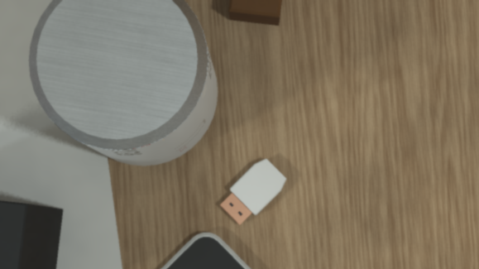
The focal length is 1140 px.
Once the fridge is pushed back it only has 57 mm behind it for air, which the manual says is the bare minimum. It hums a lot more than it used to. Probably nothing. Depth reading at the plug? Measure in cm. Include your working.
Real size ≈ 1.9 cm
Endpoints: (239, 178), (266, 205)
Size in pixels = sqrt((266 - 239)^2 + (205 - 178)^2) = 38 px
Distance from the camera = focal length * real size / size in pixels = 1140 * 1.9 / 38 = 57.0 cm
